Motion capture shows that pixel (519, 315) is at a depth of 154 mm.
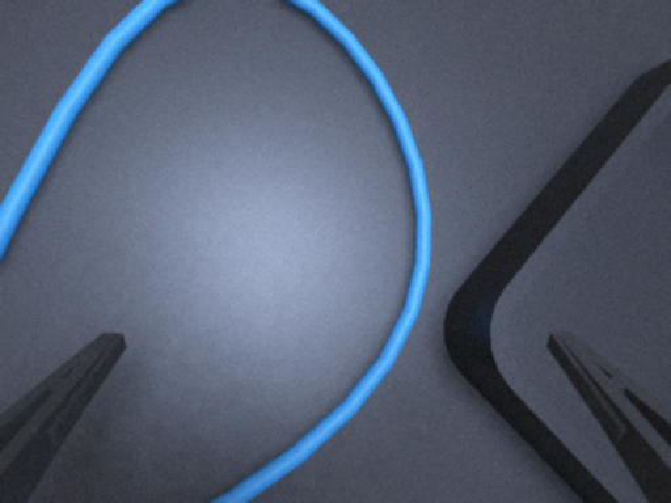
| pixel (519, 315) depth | 154 mm. |
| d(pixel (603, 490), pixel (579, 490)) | 21 mm. |
